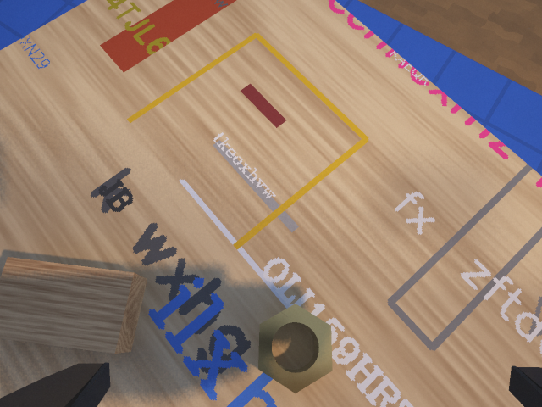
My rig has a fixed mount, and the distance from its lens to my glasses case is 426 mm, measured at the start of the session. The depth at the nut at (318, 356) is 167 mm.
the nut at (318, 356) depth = 167 mm.
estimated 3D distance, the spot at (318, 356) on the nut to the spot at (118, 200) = 130 mm.
